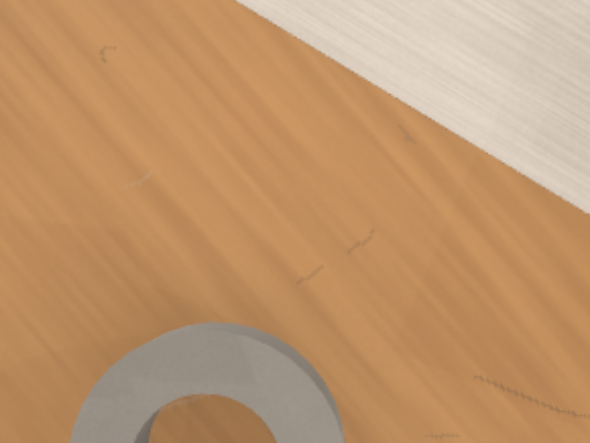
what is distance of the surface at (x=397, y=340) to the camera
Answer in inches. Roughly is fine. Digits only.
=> 8
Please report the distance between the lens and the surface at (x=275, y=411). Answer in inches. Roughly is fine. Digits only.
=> 7
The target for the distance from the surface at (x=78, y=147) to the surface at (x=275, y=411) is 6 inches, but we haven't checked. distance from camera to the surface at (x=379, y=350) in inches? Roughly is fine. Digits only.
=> 8
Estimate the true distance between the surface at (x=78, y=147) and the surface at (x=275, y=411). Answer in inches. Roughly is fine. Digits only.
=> 3
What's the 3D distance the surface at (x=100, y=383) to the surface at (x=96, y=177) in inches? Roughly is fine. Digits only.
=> 2
